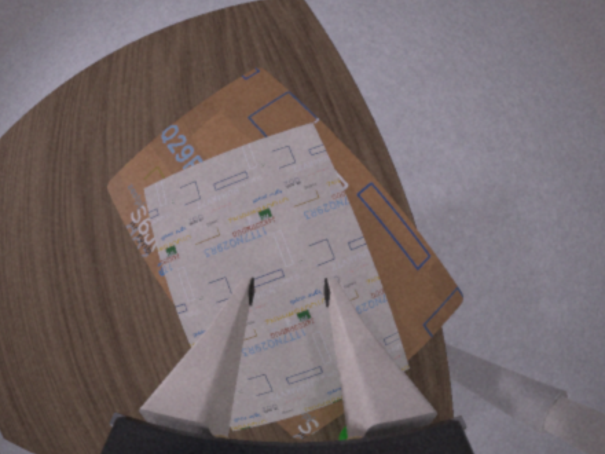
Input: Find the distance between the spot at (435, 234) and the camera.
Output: 1160mm
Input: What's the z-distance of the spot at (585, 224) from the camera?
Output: 1247mm
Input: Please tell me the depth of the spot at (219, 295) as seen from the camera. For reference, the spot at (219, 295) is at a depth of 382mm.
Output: 382mm
